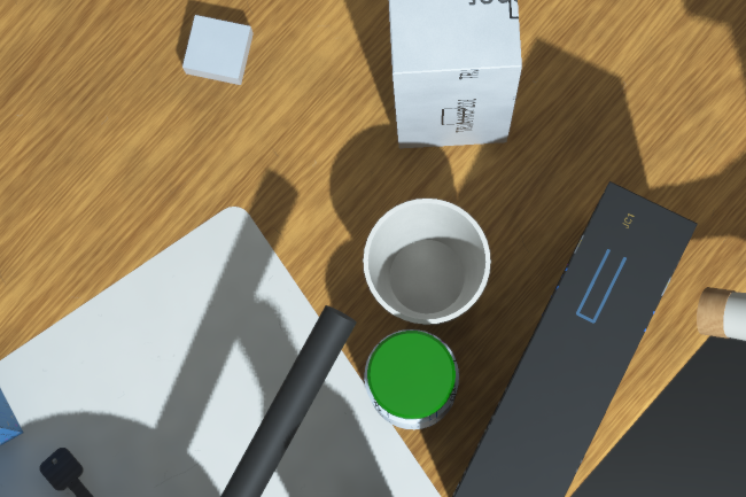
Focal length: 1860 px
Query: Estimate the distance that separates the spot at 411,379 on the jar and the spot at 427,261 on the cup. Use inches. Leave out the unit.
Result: 5.2
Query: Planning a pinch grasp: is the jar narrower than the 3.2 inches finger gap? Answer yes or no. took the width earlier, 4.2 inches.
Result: no
